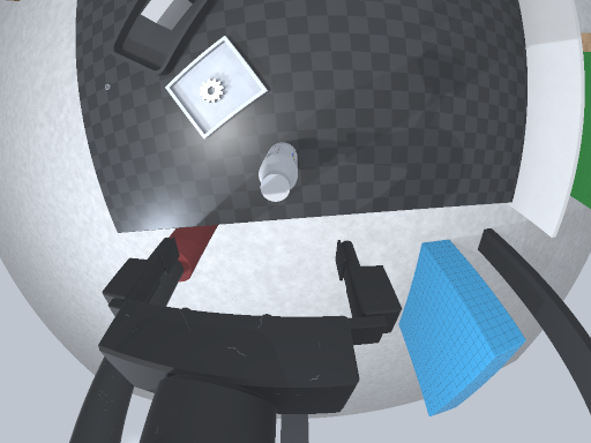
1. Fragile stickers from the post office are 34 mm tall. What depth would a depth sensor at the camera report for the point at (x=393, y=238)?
Approximately 1274 mm.
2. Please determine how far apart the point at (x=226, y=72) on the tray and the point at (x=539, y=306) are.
Approximately 1588 mm.
